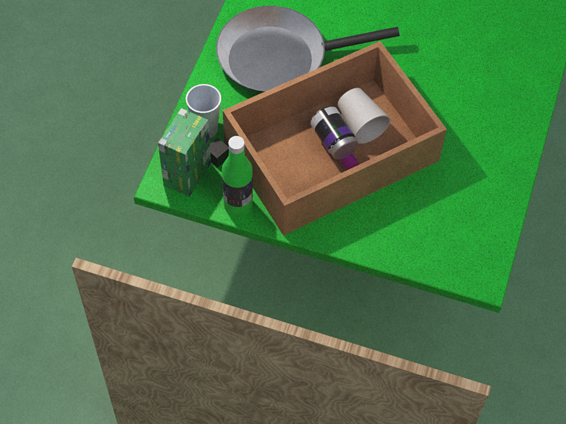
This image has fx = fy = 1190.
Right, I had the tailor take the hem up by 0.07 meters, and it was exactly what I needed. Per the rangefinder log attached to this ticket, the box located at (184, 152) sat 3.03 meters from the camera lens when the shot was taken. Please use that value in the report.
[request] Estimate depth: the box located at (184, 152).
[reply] 3.03 meters.
